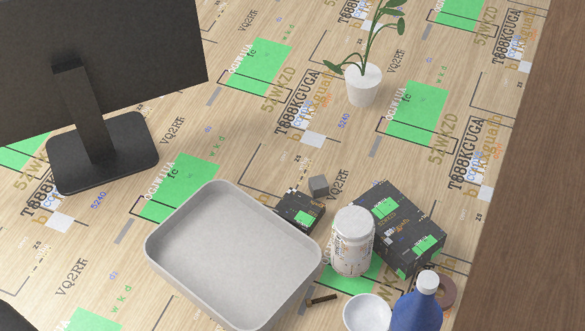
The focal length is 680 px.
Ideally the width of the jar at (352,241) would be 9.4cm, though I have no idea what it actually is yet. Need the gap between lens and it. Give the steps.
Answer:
Actual size ≈ 7.4 cm
Edge pixels: (331, 240), (373, 243)
Size in pixels = √((373 − 331)² + (243 − 240)²) = 42 px
Depth = focal length × actual size ÷ size in pixels = 680 × 7.4 ÷ 42 = 119.8 cm
